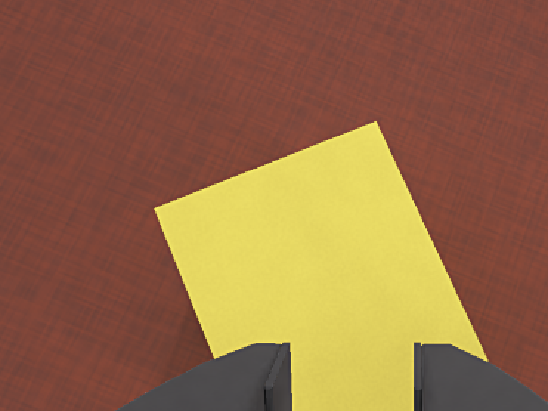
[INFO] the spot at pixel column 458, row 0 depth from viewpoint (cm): 30.1
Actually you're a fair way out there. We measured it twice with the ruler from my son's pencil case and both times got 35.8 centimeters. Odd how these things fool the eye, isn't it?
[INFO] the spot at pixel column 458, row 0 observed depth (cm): 35.8
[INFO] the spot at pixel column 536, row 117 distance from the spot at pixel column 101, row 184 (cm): 19.2
